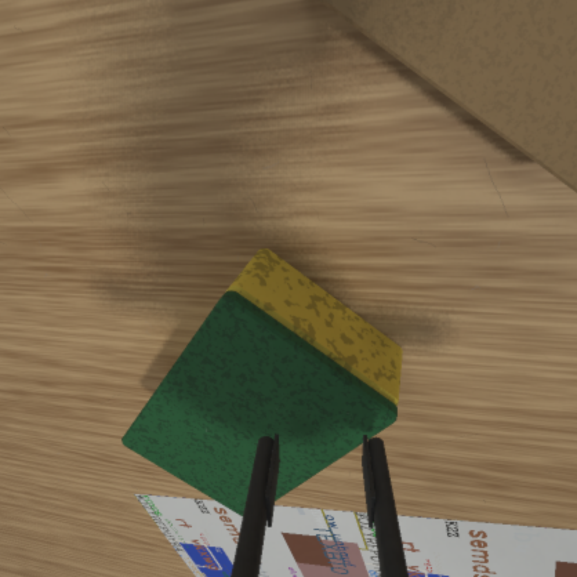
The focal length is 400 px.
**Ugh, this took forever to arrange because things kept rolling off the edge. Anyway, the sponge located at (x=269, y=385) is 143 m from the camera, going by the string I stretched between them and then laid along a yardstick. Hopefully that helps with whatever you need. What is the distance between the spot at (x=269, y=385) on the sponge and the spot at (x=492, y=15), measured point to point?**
119 mm

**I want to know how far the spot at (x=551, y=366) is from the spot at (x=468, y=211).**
73 mm

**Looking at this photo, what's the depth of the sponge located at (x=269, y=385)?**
Roughly 143 mm. The 143 m figure must have the wrong number or unit.

